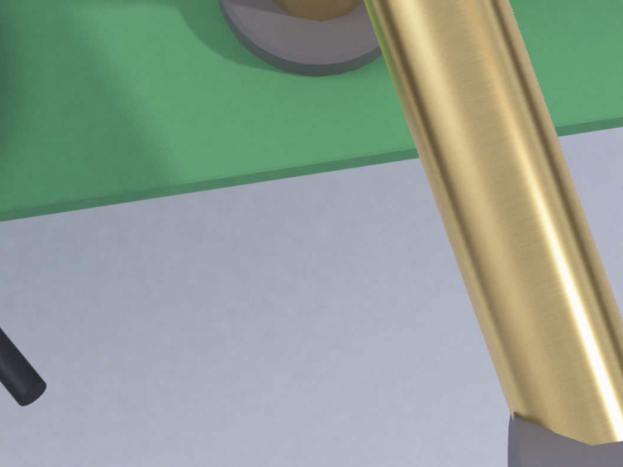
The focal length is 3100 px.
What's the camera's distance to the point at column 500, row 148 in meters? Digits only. 1.79
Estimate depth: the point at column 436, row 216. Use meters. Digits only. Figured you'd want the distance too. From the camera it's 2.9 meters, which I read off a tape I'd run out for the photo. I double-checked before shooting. 2.9
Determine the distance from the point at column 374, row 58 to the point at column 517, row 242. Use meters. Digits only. 0.34
